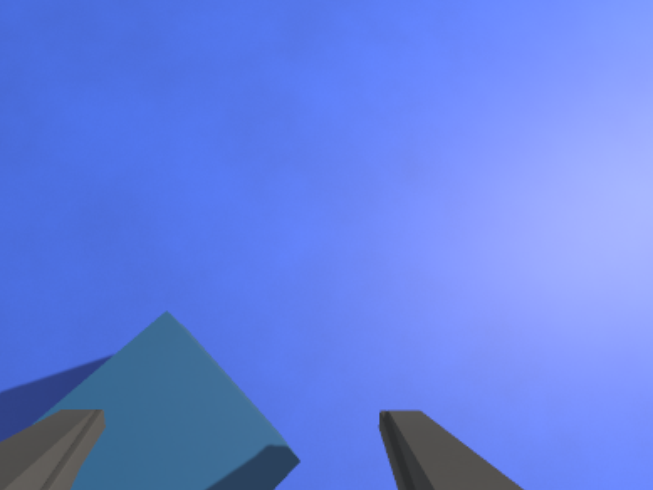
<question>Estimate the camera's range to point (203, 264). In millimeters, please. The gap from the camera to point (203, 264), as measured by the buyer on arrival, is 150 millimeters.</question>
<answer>150 millimeters.</answer>
